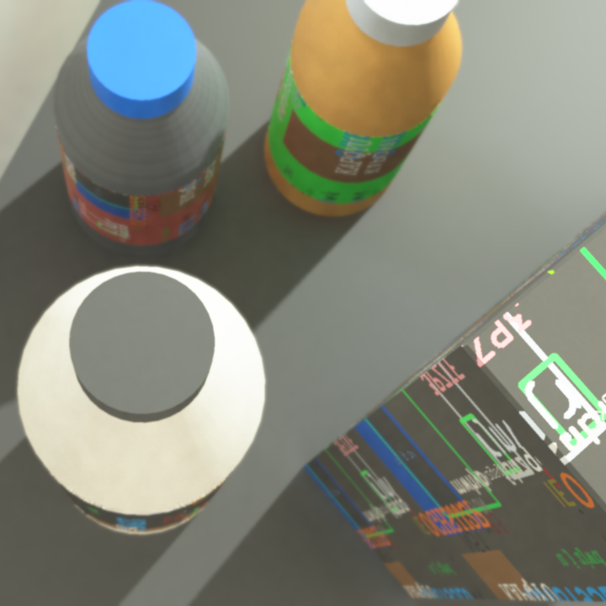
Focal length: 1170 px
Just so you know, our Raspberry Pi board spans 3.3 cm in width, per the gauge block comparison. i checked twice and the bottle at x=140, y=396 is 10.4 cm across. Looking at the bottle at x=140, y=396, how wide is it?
10.4 cm

